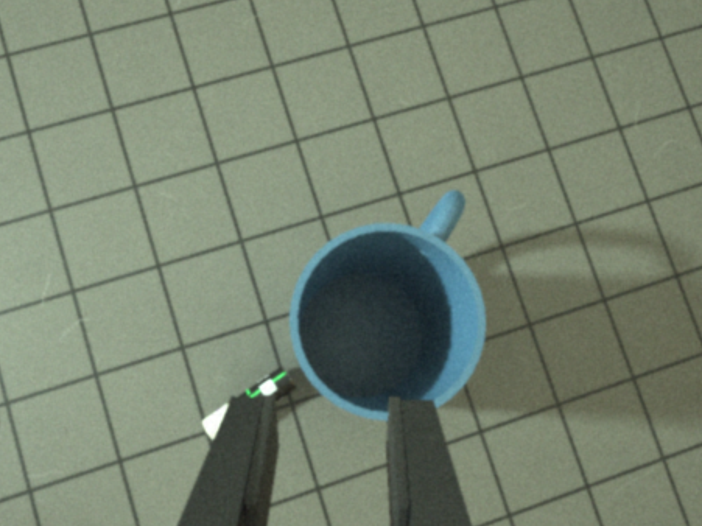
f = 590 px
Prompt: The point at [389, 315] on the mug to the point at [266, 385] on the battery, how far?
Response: about 77 millimeters

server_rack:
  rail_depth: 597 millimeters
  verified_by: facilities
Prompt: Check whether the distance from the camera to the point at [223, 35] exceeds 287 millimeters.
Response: yes

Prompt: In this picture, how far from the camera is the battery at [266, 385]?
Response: about 308 millimeters

